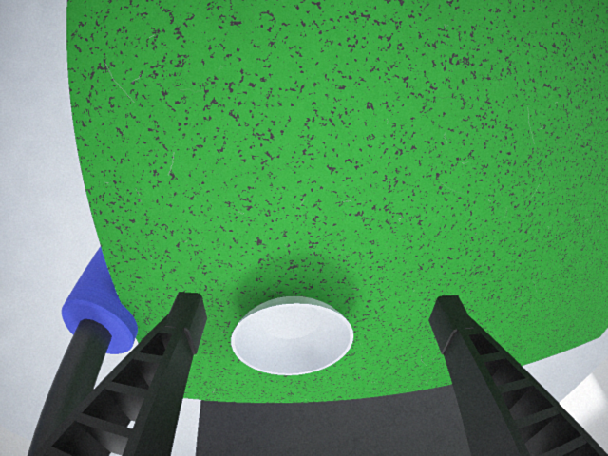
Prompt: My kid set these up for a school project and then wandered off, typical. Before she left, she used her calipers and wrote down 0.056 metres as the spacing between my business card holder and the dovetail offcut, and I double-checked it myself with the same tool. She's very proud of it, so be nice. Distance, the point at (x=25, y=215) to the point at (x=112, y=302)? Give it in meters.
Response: A straight line from the point at (x=25, y=215) to the point at (x=112, y=302) would be 1.019 metres long.

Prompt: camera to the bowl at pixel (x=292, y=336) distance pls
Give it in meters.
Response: Along the camera's viewing axis, the bowl at pixel (x=292, y=336) is 0.309 metres out.

